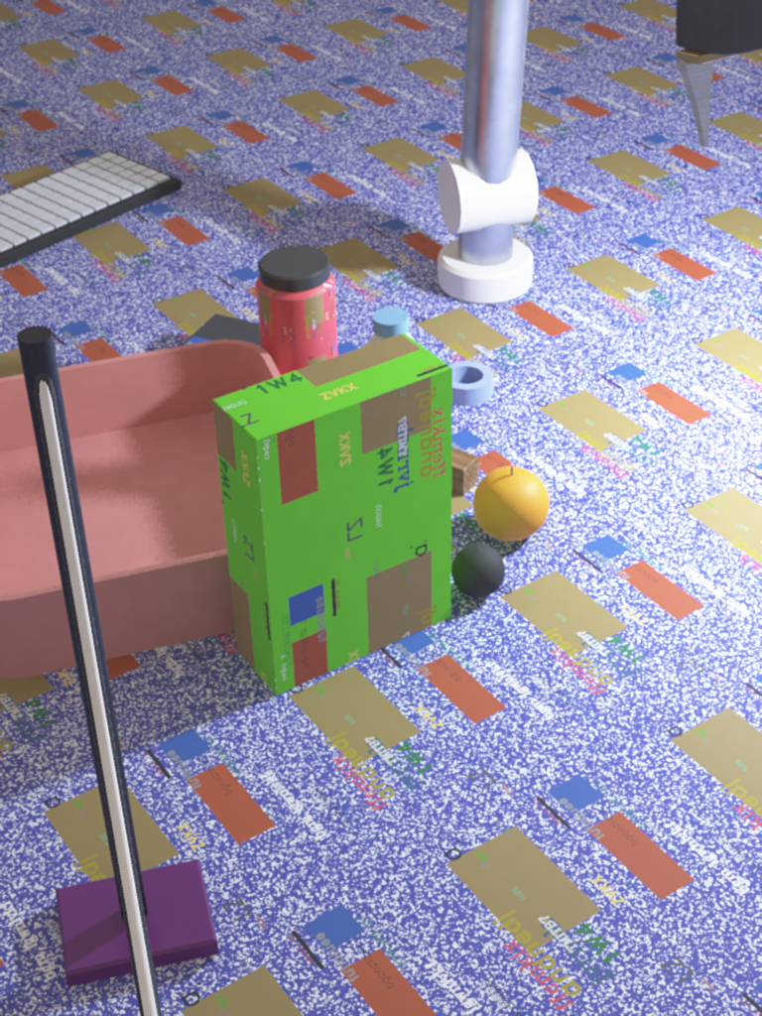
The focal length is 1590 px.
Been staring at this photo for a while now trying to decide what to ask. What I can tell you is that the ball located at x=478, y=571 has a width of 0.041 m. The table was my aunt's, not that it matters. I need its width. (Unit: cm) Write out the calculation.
Actual size = 4.1 cm (given)
There's nothing to calculate: the width is 4.1 cm.
